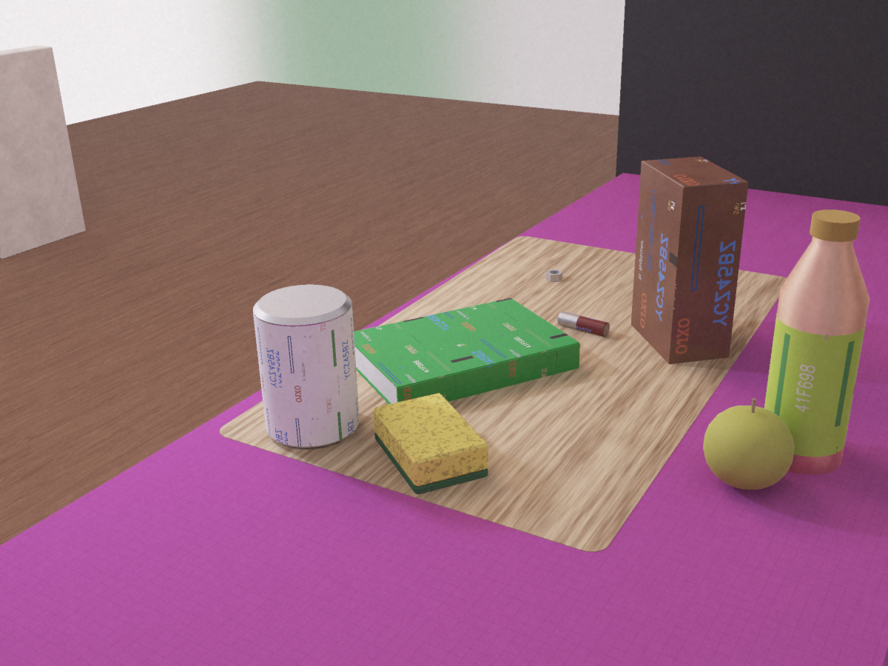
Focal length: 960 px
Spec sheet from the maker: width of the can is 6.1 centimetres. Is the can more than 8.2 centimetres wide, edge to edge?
nope

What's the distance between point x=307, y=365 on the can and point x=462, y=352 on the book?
A straight line from point x=307, y=365 on the can to point x=462, y=352 on the book would be 14.8 centimetres long.

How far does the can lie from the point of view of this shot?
Seen from the camera, the can lies at a depth of 60.3 centimetres.

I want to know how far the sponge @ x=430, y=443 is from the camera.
In camera coordinates, the sponge @ x=430, y=443 has a depth of 58.9 centimetres.

